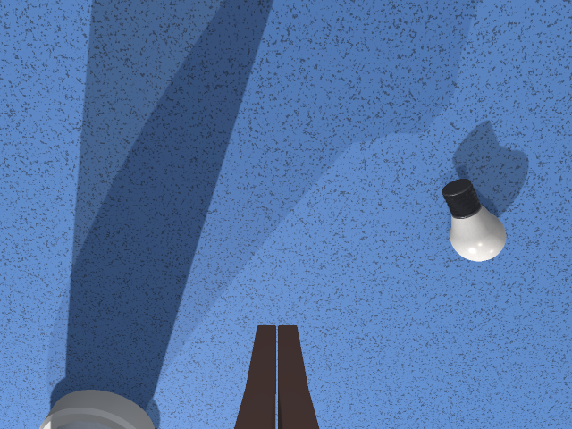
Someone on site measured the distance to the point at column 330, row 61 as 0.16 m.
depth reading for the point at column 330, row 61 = 0.16 m
